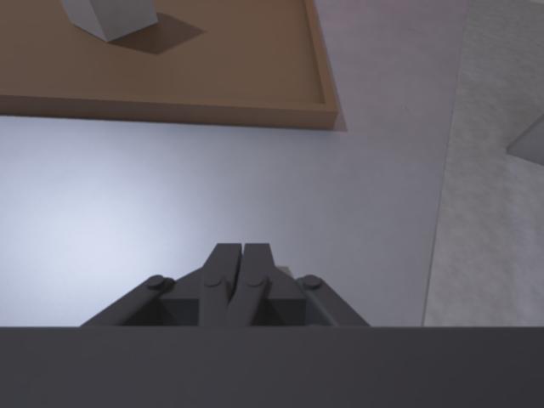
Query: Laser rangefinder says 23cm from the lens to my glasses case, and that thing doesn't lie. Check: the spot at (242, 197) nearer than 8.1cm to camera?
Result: No.
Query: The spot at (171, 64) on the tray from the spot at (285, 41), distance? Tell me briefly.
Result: Roughly 8.5cm.
